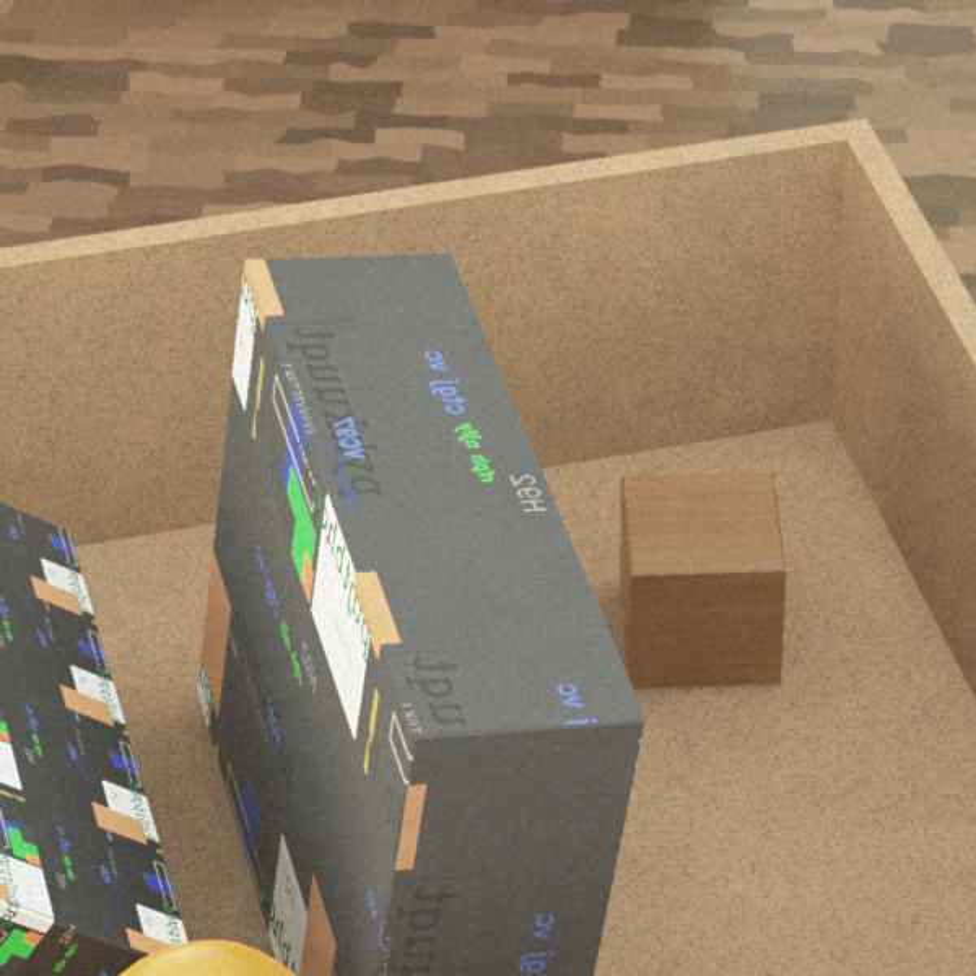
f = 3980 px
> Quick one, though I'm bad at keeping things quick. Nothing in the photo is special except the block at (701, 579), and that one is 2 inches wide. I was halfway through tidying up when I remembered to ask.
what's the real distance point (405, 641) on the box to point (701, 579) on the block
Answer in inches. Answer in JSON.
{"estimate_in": 8.8}
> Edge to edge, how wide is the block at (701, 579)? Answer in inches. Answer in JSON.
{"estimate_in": 2}
